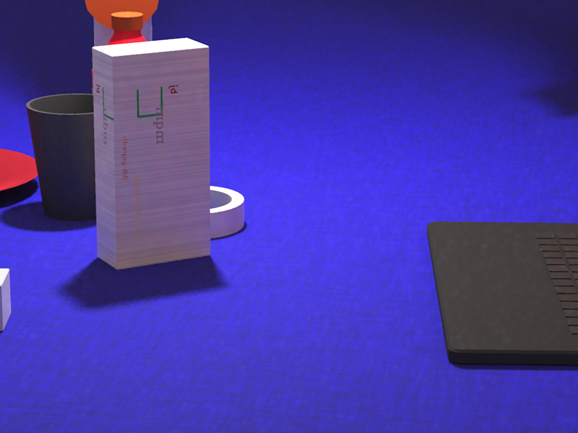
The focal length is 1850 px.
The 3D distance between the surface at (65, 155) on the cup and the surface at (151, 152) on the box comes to 0.16 meters.
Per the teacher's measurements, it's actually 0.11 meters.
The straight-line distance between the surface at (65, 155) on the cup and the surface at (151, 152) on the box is 0.11 meters.
